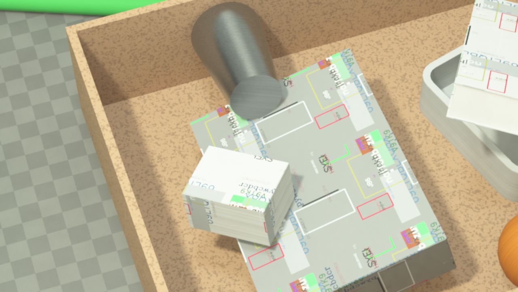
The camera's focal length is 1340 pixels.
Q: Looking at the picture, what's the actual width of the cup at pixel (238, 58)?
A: 0.06 m
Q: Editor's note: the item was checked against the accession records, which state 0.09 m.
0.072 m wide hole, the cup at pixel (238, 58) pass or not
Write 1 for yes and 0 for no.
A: 0
